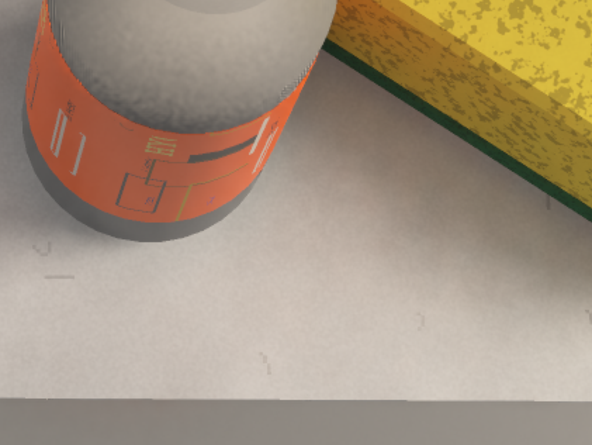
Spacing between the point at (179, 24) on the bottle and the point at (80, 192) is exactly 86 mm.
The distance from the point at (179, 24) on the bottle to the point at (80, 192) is 86 mm.
